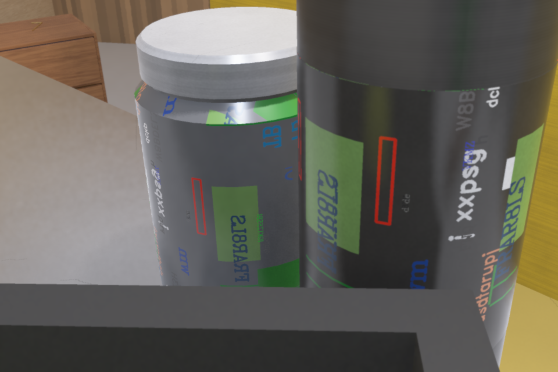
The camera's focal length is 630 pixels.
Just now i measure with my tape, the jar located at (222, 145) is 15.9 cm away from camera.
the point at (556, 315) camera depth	19.2 cm
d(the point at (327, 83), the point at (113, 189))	17.8 cm
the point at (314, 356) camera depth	10.2 cm
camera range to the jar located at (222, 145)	15.9 cm
